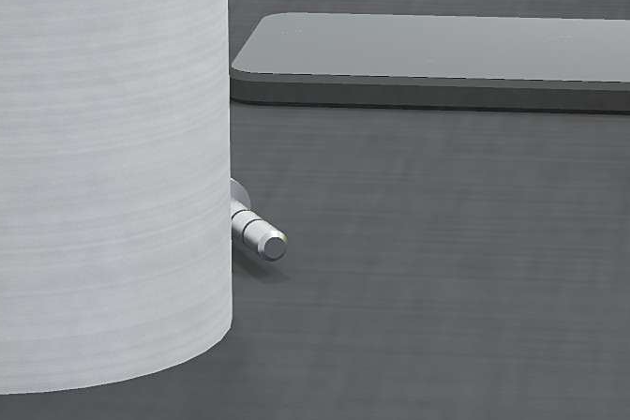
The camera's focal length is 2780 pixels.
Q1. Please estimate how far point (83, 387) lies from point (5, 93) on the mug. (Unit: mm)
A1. 55 millimeters

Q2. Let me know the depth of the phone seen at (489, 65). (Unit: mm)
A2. 692 millimeters

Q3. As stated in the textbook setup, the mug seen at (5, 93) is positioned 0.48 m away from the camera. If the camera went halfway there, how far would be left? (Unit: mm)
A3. 240 millimeters

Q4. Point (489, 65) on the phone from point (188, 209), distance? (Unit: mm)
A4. 214 millimeters

